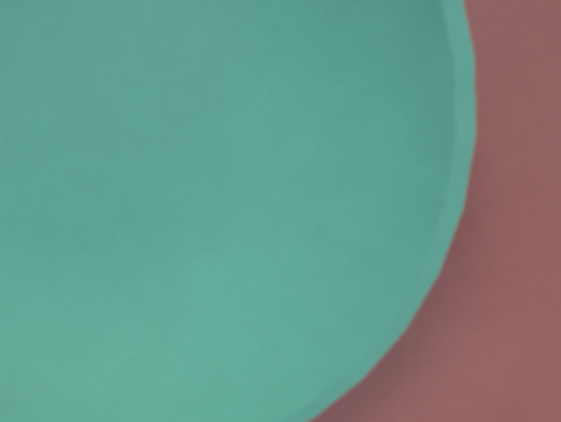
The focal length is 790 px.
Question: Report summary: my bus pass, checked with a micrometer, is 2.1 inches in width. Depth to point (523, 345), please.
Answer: The depth is 6.8 inches.

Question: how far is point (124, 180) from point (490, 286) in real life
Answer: 3.1 inches

